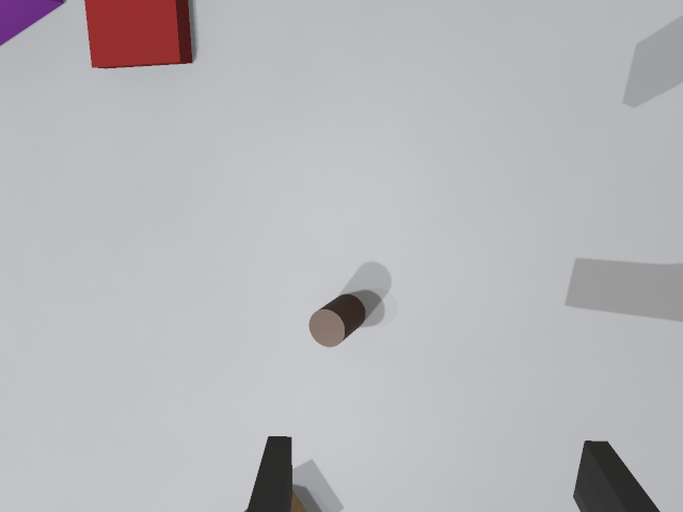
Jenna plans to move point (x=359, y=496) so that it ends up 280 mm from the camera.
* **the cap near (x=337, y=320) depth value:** 227 mm
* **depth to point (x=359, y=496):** 269 mm
